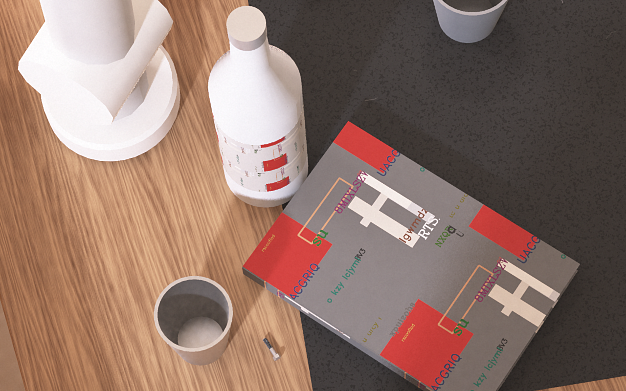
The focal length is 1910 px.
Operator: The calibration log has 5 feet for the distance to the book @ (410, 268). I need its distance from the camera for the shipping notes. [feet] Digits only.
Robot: 5
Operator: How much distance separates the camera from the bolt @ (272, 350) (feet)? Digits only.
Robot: 5
